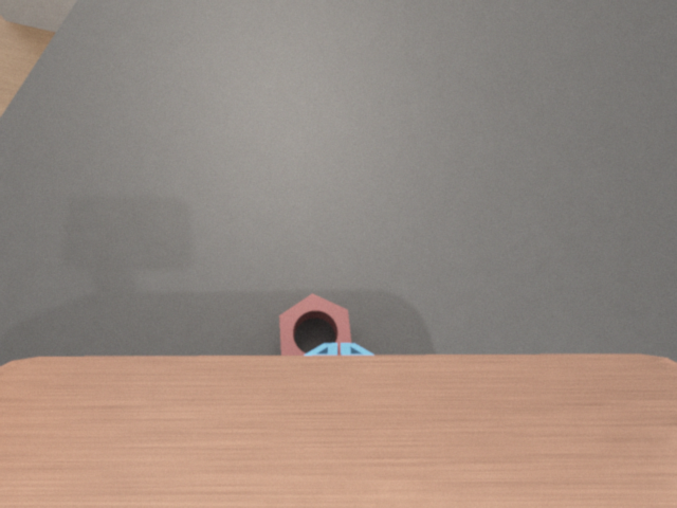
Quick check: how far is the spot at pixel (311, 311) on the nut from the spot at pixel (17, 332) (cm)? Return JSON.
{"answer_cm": 11.3}

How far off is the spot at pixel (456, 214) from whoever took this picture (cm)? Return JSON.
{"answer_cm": 18.6}

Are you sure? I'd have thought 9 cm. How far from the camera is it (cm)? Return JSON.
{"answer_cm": 18.6}

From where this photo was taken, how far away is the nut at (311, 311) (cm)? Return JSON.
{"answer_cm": 15.3}

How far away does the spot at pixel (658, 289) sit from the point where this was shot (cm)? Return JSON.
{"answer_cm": 17.9}

